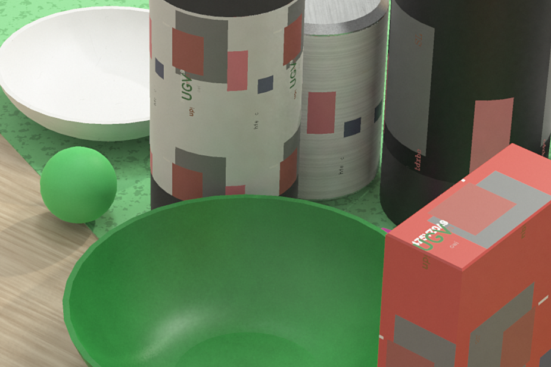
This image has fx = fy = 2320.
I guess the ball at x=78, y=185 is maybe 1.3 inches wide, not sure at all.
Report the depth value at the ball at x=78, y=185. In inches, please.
46.6 inches

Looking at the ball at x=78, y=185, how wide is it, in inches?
1.5 inches

